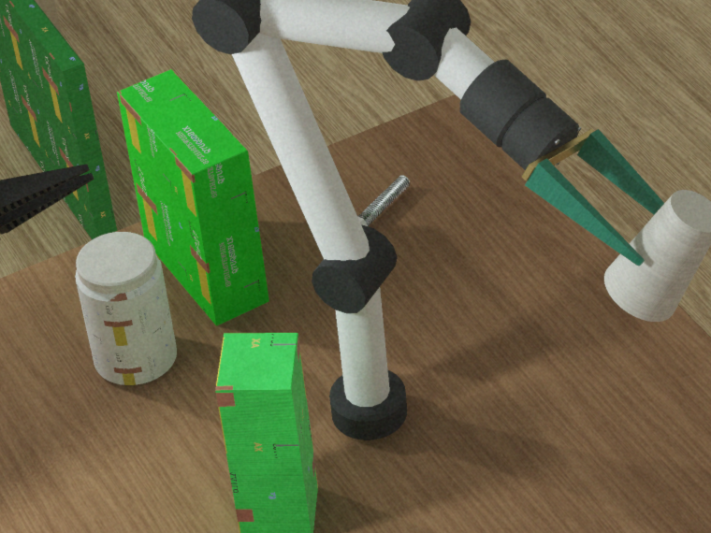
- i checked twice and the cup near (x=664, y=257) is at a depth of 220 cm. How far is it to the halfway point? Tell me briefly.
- Going by the figure you gave, it's 110 cm.
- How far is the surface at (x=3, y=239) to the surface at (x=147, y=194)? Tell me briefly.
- 164 cm
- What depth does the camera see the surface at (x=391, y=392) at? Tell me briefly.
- 262 cm from the camera.
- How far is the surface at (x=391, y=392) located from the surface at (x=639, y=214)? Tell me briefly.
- I get 178 cm.
